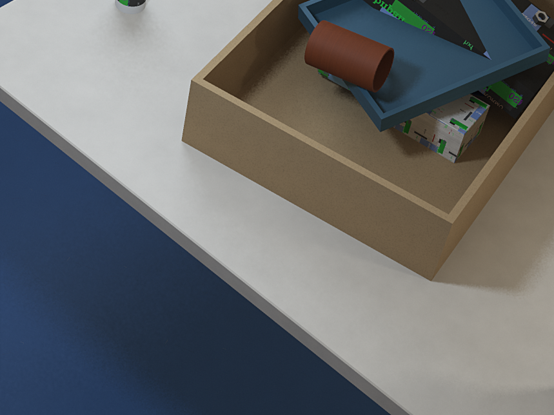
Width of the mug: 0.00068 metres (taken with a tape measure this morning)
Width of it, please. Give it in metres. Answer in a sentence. 0.00068 metres can't be right. It looks like about 0.06 metres.
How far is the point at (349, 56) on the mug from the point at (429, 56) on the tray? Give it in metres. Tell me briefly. About 0.16 metres apart.
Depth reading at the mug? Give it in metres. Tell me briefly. 2.06 metres or so.
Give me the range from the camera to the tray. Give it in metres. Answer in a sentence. The camera is 2.17 metres from the tray.
